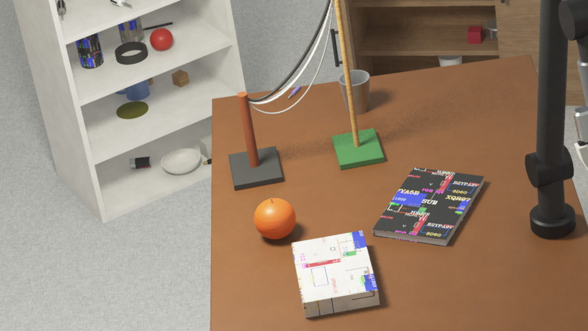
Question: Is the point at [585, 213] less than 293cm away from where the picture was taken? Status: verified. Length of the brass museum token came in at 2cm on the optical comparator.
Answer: No.

